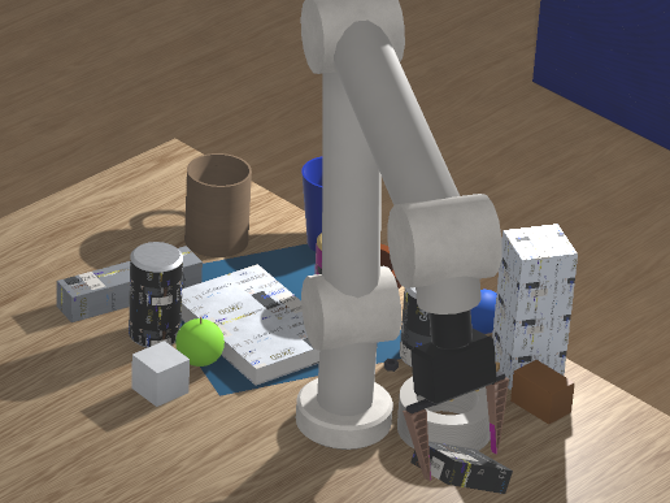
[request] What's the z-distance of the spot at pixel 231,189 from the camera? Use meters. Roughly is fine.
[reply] around 4.1 metres
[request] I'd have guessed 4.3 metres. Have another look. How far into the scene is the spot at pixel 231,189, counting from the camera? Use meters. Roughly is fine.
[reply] around 4.1 metres
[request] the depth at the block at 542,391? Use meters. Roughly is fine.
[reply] around 3.9 metres
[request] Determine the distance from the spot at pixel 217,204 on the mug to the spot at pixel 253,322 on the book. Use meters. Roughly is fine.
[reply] around 0.2 metres
